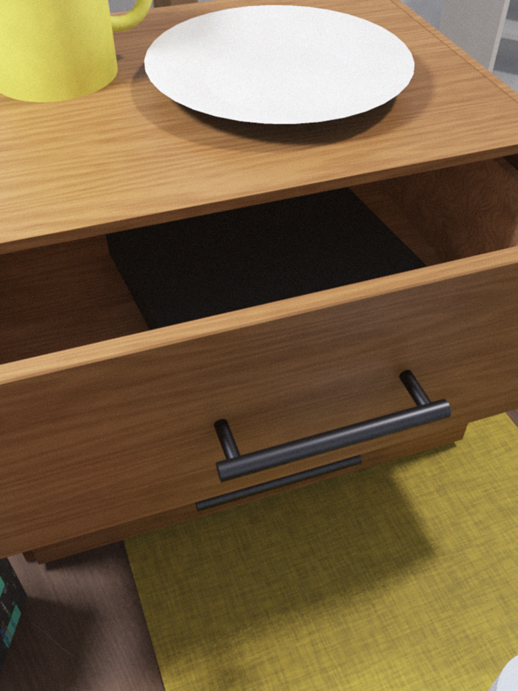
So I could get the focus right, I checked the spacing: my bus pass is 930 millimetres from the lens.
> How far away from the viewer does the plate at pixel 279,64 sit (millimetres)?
507
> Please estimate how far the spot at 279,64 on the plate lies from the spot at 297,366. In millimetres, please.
251
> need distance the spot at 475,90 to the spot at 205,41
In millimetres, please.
197
